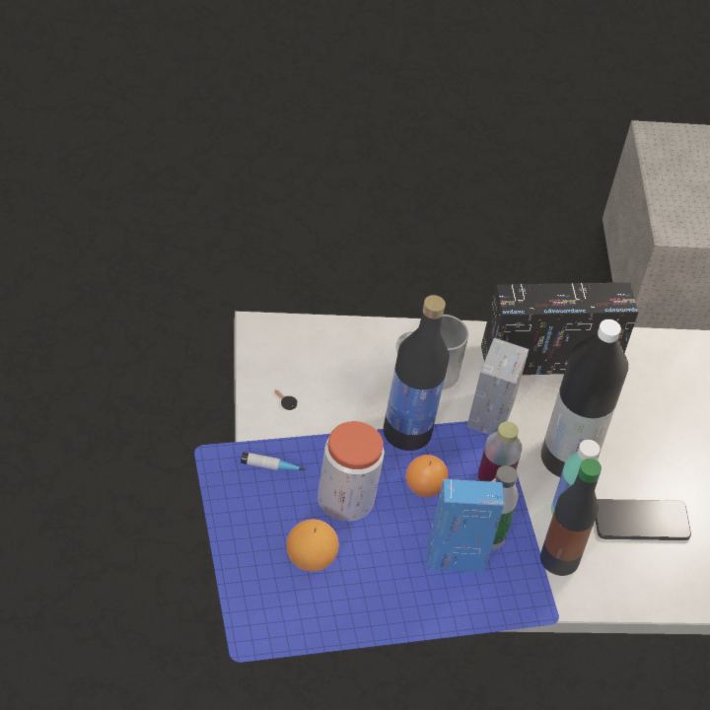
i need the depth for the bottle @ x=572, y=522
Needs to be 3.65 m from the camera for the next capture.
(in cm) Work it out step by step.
True size ≈ 5.7 cm
Edge pixels: (554, 510), (592, 522)
Size in the image = √((592 − 554)² + (522 − 510)²) = 40 px
Focal length ≈ 1960 px
Distance from the camera = focal length × true size / size in the image = 1960 × 5.7 / 40 = 279.3 cm
